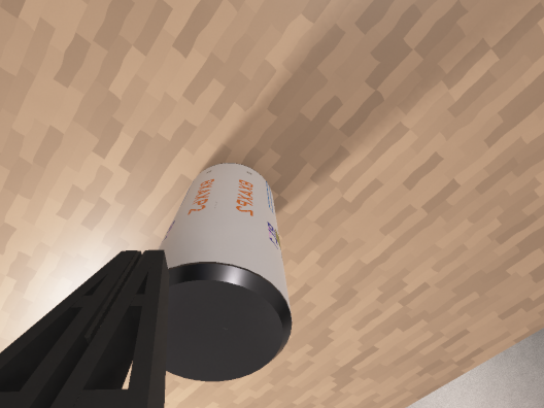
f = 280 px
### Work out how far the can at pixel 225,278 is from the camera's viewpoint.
approx. 0.098 meters

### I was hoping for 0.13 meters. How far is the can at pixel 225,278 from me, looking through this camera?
approx. 0.098 meters

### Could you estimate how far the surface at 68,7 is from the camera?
approx. 0.156 meters

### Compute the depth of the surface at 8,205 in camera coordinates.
approx. 0.208 meters

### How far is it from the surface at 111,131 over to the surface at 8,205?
approx. 0.108 meters

